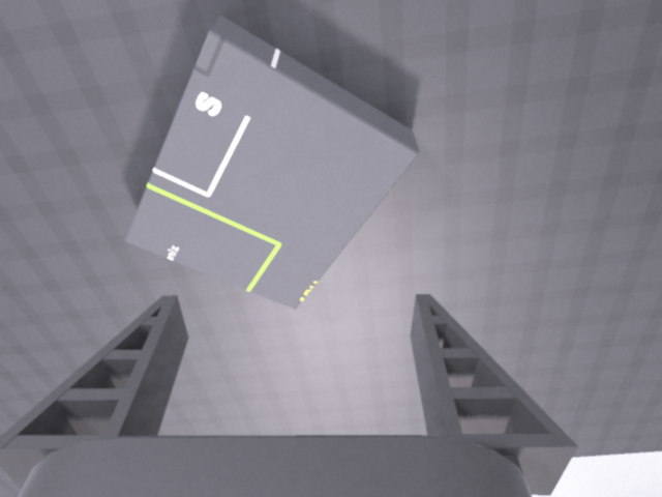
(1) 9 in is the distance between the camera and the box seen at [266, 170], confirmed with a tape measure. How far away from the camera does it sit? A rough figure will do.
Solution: 9 in
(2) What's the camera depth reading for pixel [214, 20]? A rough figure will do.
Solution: 8 in
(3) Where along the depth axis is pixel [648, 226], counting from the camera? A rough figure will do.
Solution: 11 in
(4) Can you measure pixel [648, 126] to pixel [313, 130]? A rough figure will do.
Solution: 7 in
